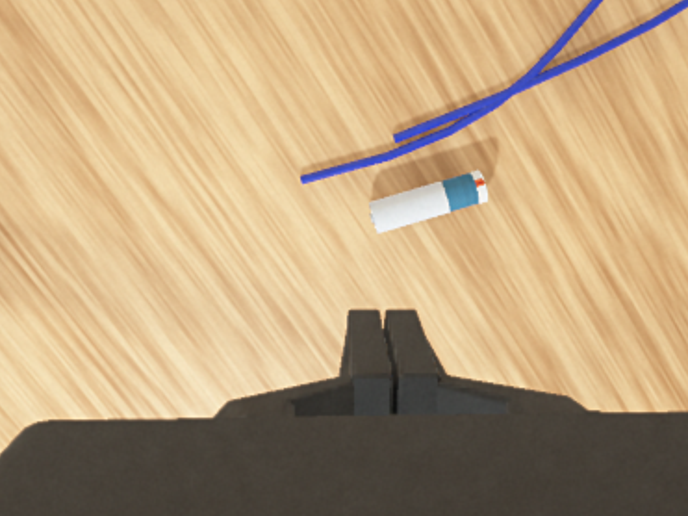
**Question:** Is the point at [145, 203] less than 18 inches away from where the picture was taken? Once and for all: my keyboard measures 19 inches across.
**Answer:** yes

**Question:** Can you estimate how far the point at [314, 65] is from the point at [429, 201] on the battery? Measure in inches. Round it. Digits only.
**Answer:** 4

